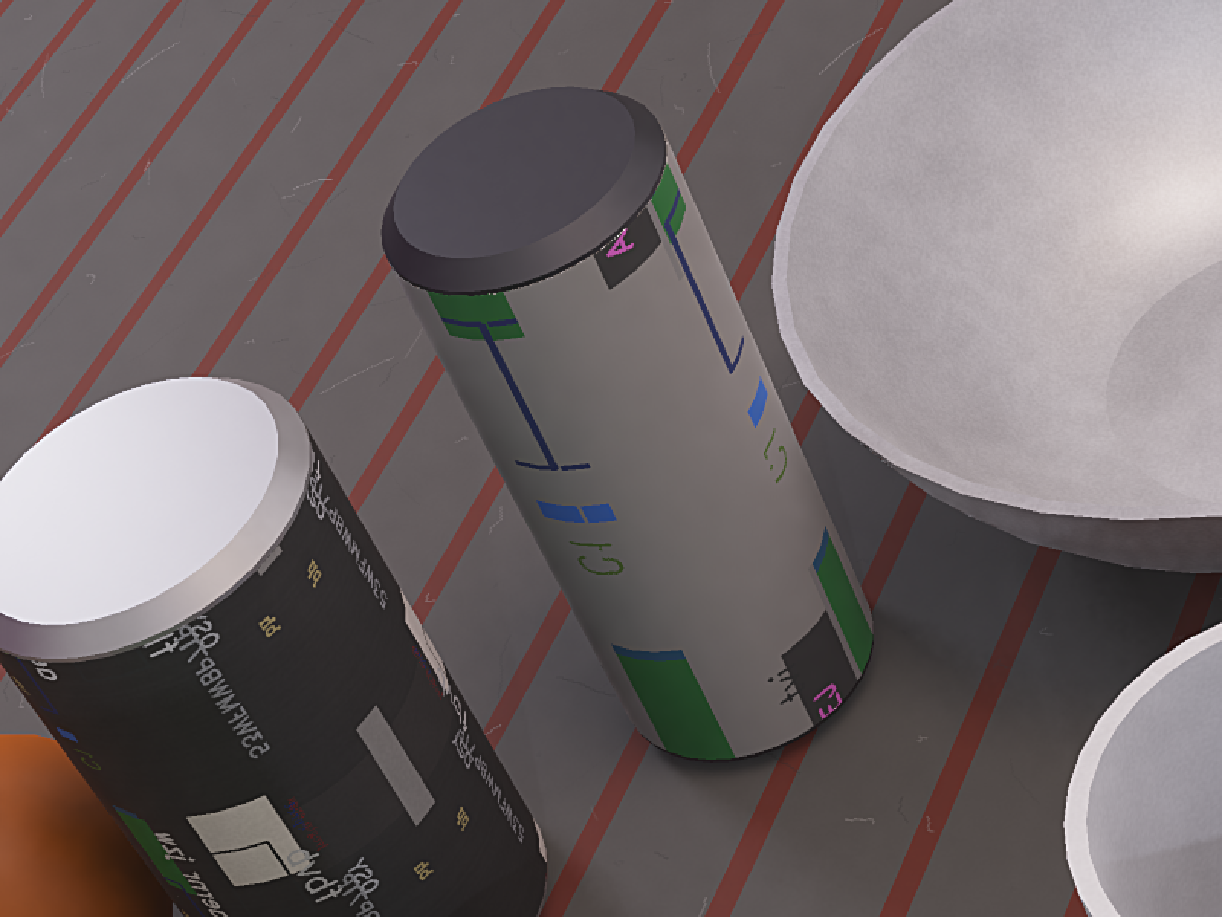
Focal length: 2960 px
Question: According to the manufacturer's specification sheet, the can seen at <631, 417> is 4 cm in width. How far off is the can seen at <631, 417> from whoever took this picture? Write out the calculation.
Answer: Physical span = 4.0 cm (your figure)
Endpoints: (509, 489), (763, 362)
Apparent span = √((763 − 509)² + (489 − 362)²) = 284 px
Depth = focal length × physical span / apparent span = 2960 × 4.0 / 284 = 41.7 cm
